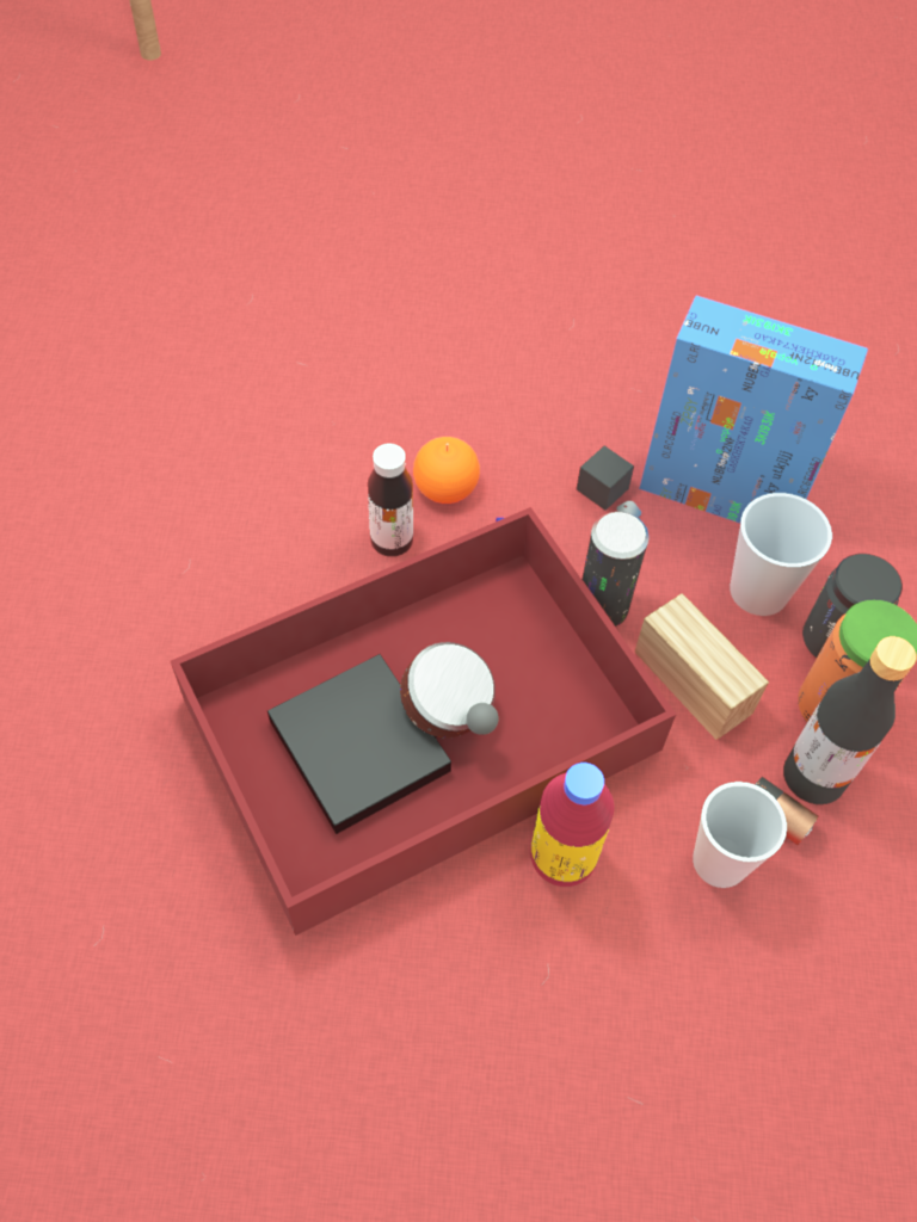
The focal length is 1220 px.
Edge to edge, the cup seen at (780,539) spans 8 centimeters.
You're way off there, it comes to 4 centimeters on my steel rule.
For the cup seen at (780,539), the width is 4 centimeters.
